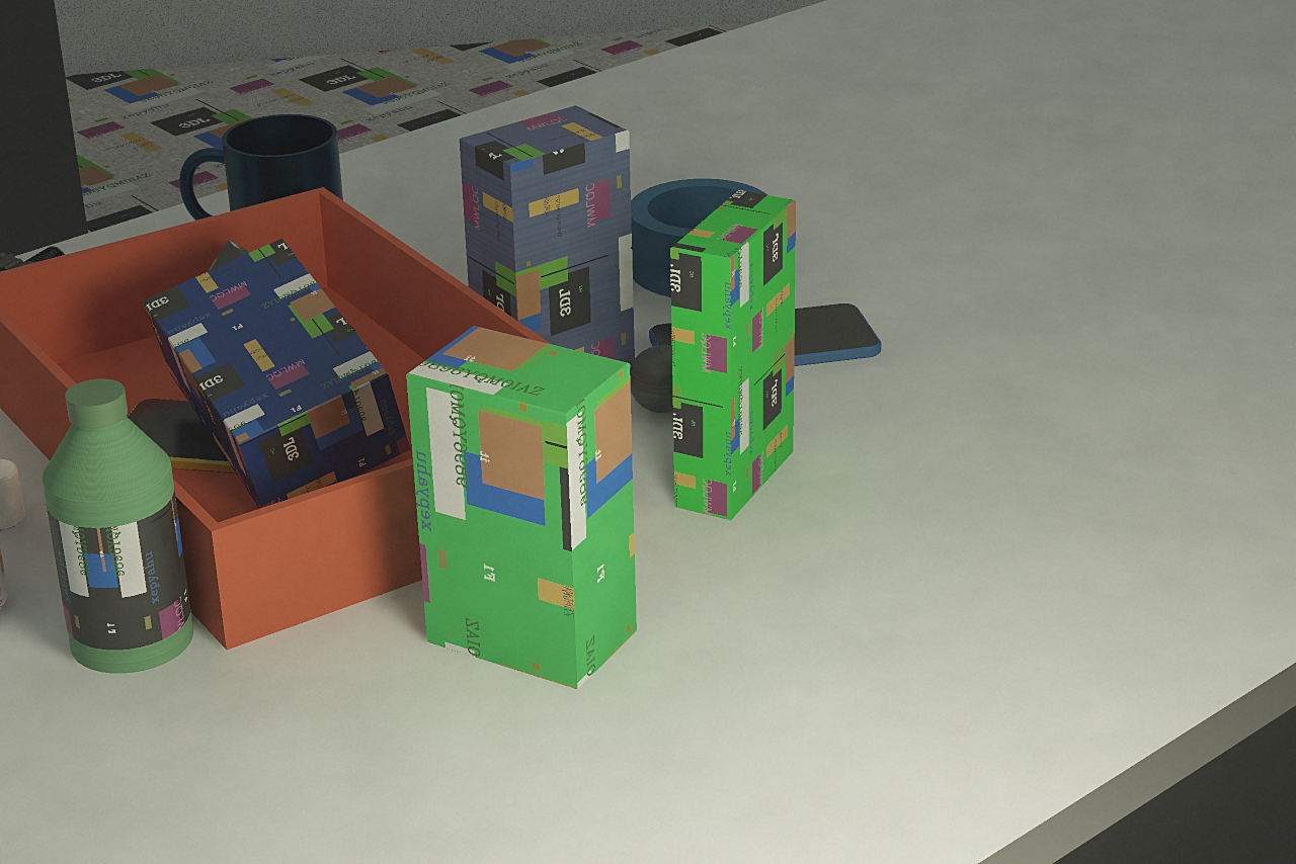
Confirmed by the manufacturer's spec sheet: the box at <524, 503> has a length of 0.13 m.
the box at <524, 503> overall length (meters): 0.13
